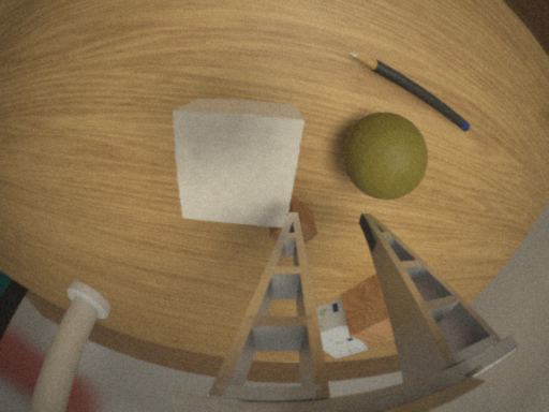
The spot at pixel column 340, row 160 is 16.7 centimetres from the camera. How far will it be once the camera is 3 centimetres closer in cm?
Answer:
13.7 centimetres
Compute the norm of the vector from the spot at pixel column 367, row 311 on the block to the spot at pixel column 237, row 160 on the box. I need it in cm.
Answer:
about 21.1 centimetres
